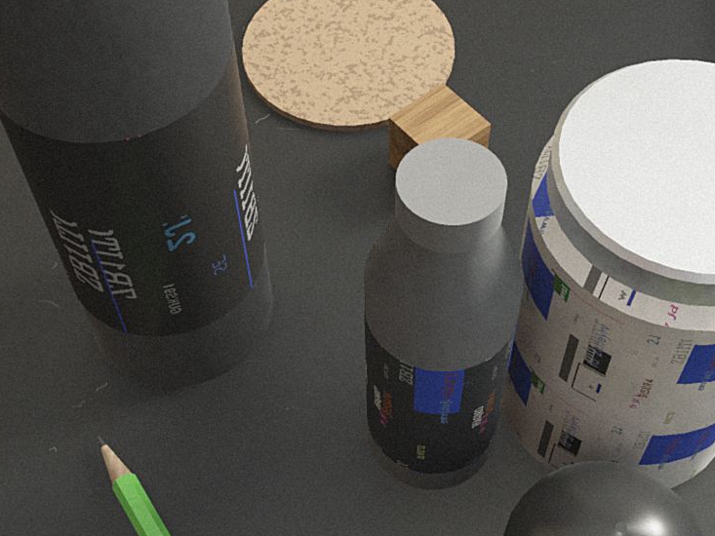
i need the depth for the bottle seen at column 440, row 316 31.6 cm
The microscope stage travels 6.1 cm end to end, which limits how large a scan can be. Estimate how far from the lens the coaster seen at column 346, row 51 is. 53.4 cm
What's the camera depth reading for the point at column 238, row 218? 37.9 cm
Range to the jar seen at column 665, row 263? 29.4 cm
